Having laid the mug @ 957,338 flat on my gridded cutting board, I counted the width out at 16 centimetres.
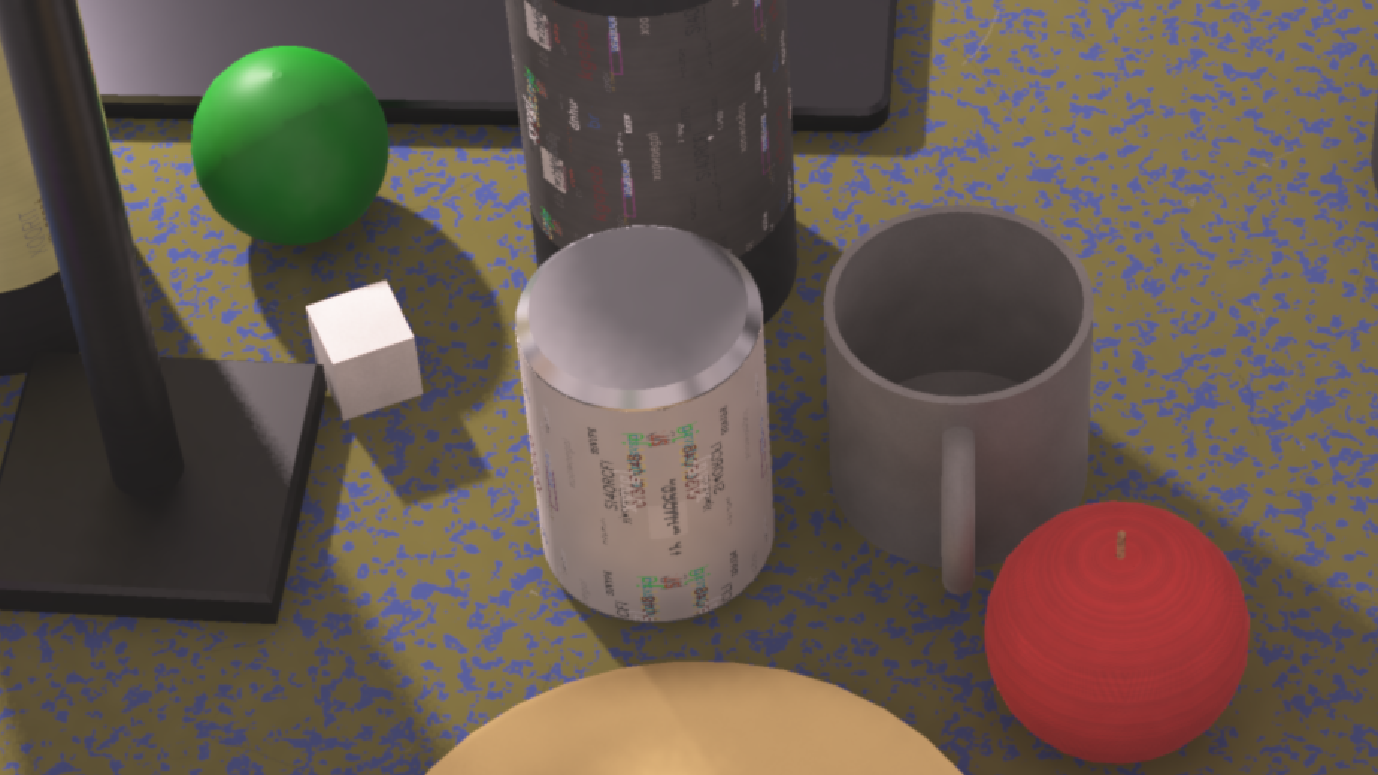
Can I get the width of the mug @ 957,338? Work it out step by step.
True span = 16.0 cm (as stated)
There's nothing to calculate: the width is 16.0 cm.
